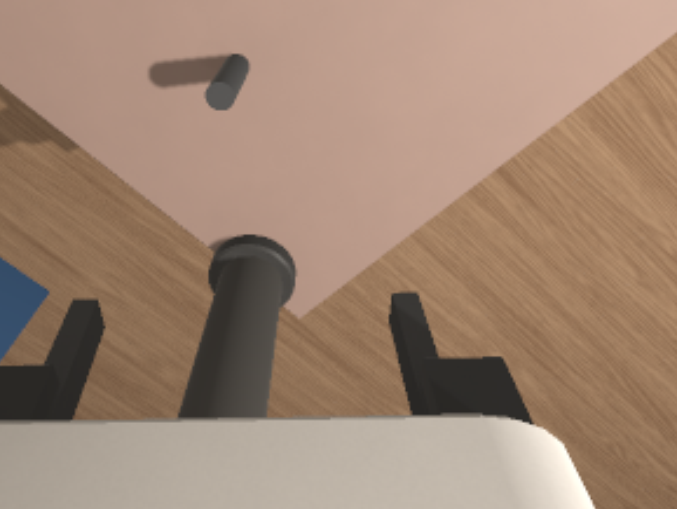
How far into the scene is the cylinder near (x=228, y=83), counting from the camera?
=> 38.3 centimetres.
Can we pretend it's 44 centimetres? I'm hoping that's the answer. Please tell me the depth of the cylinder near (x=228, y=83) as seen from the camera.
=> 38.3 centimetres.
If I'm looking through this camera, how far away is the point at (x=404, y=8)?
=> 42.7 centimetres.
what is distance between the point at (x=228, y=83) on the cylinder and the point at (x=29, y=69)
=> 21.2 centimetres.
